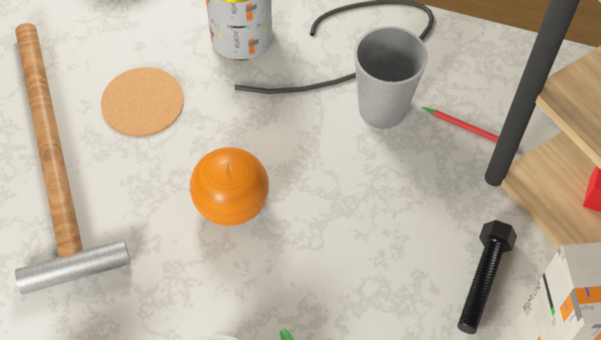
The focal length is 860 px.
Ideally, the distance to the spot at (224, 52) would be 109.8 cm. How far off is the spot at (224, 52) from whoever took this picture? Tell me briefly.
Looks like 100.8 cm.

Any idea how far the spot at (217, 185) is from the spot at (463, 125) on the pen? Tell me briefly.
I'd say 29.6 cm.

